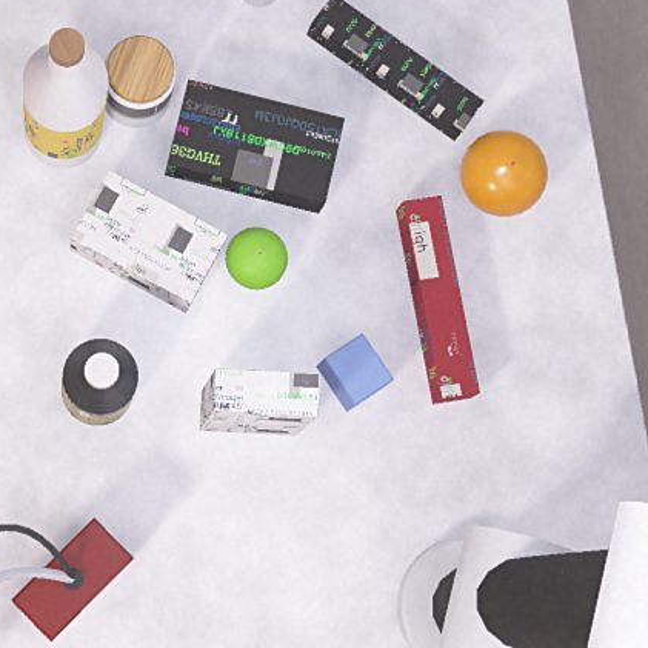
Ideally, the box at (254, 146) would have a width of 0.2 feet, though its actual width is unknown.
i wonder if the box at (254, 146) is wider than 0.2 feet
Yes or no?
yes
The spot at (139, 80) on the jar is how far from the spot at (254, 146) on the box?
~0.4 feet
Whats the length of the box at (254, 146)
~0.5 feet
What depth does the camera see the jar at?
~6.5 feet
